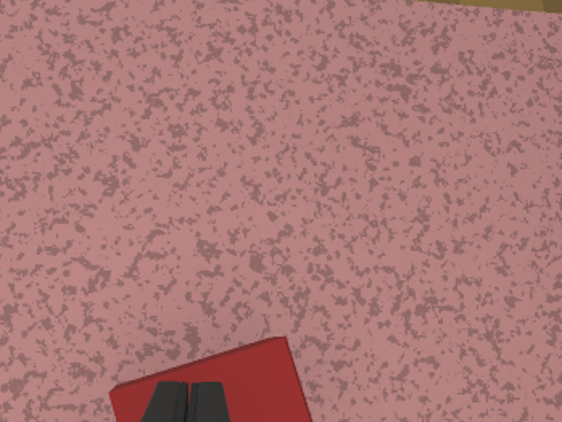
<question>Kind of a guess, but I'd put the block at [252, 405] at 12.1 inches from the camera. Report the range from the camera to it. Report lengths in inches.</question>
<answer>about 6.7 inches</answer>
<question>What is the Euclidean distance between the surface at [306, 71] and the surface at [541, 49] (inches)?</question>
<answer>about 3.5 inches</answer>
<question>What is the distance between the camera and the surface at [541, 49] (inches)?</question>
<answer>about 9.6 inches</answer>
